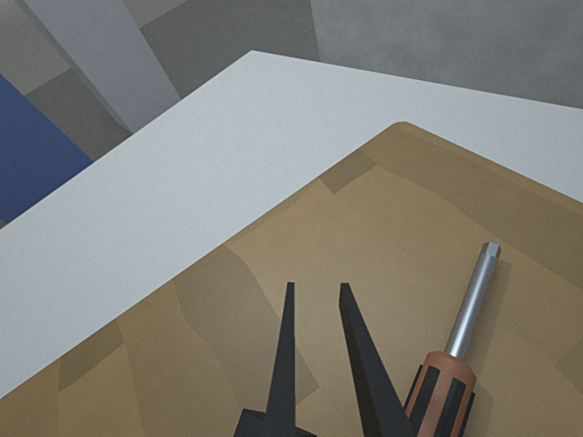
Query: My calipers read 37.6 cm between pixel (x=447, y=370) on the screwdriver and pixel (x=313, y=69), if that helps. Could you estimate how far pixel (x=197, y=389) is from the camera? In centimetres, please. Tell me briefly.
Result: The depth is 18.3 centimetres.
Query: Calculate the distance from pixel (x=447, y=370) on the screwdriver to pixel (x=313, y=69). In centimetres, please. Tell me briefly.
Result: That's given as 37.6 centimetres.
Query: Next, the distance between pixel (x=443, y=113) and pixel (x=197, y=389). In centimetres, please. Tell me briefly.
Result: Straight line: 31 centimetres.
